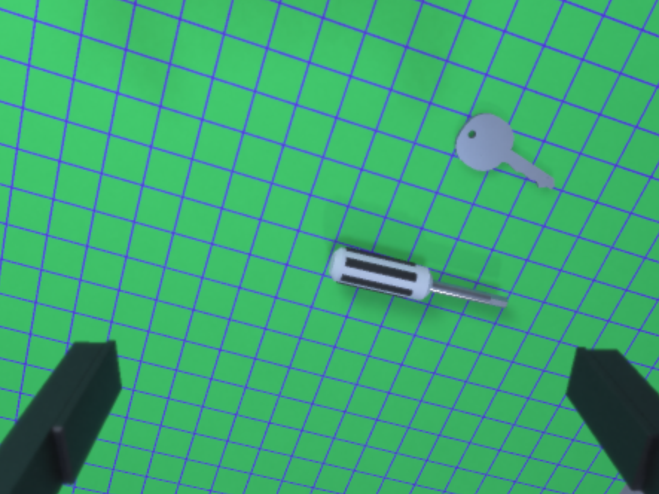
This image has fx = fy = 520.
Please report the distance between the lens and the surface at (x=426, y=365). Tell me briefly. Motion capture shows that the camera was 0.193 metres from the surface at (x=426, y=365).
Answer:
The range from the camera to the surface at (x=426, y=365) is 0.193 metres.
